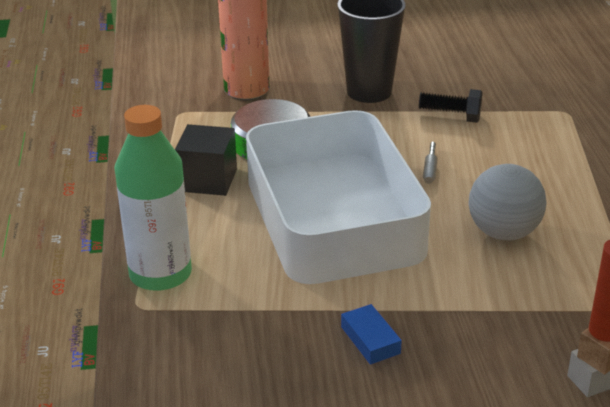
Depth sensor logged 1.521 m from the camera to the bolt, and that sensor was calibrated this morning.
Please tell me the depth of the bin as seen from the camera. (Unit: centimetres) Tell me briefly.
The distance from the camera to the bin is 138 cm.
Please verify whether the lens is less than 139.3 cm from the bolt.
No
